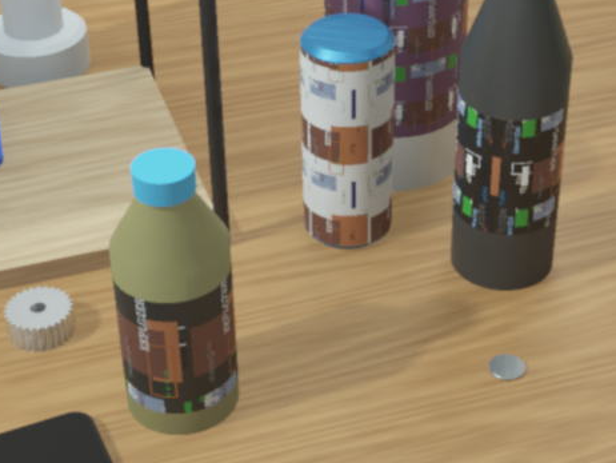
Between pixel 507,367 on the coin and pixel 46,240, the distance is 11 inches.
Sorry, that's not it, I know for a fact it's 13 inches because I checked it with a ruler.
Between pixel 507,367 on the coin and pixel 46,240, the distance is 13 inches.
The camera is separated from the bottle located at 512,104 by 35 inches.
